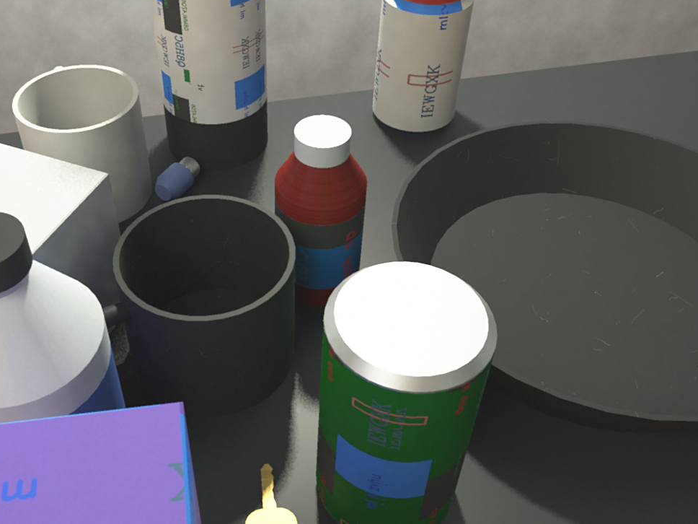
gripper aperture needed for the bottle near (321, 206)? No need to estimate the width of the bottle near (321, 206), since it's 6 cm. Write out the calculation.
Real size ≈ 6.0 cm, as given
Answer: 6.0 cm
